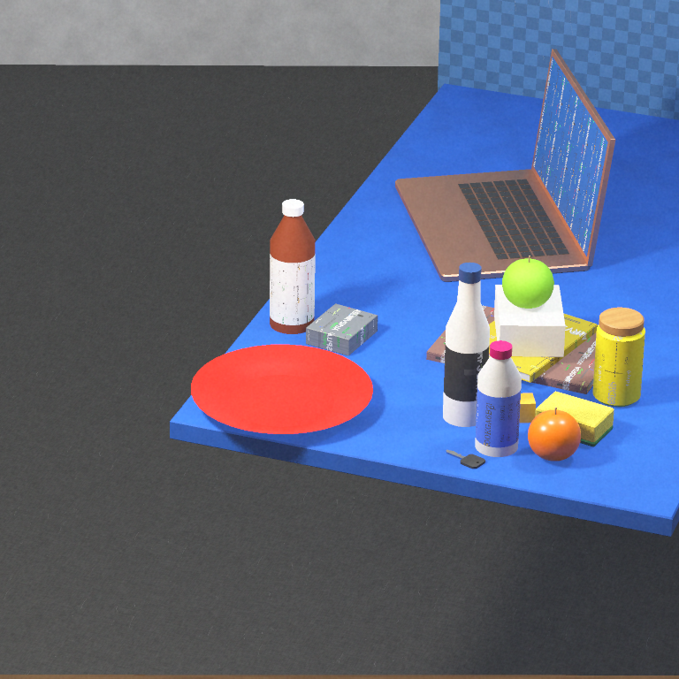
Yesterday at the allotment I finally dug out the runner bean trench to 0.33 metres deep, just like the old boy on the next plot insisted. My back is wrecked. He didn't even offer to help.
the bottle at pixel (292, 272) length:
0.2 metres
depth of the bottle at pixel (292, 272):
4.49 metres
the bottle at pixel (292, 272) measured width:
0.06 metres
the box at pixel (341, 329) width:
0.08 metres
